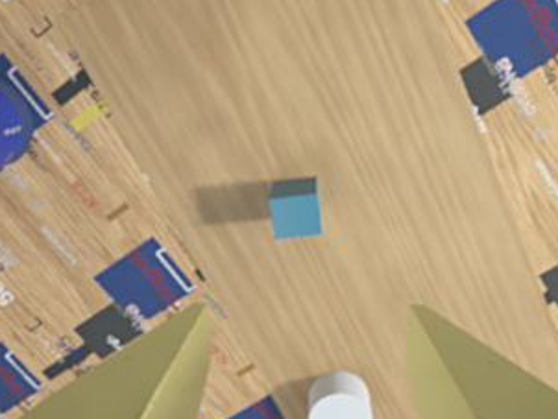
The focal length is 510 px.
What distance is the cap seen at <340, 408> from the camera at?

approximately 40.1 centimetres

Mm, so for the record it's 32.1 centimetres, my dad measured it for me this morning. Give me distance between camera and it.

32.1 centimetres

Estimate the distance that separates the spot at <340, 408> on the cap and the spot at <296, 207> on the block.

approximately 13.9 centimetres

